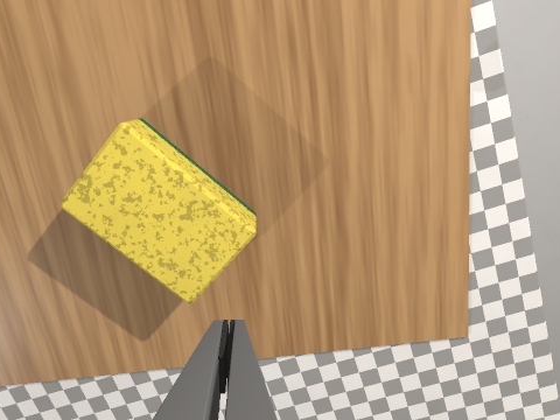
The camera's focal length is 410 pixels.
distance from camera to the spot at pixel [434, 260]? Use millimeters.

262

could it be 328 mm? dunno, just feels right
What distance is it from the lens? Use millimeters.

262

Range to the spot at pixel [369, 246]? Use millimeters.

257

